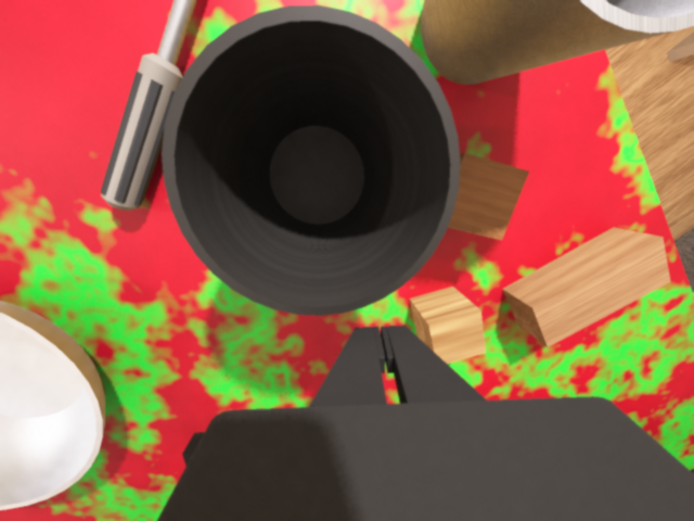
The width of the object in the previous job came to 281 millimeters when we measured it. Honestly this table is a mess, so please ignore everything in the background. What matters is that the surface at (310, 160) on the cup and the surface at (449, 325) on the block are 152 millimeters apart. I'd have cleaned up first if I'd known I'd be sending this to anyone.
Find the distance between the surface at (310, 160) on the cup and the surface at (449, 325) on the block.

152 millimeters

